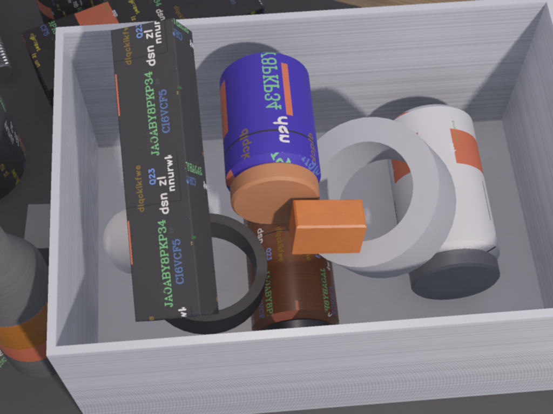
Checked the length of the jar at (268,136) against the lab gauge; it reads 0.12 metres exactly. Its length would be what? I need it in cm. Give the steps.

Actual span ≈ 12.0 cm (given)
No estimate is needed, so the answer is 12.0 cm.
